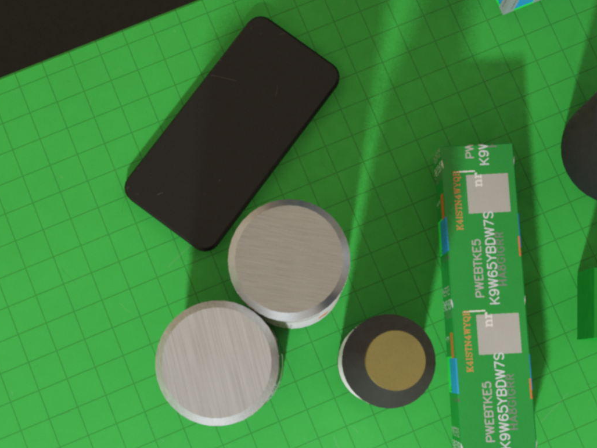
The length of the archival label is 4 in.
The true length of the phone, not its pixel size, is 5.9 in.
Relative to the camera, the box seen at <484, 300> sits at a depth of 26.5 in.
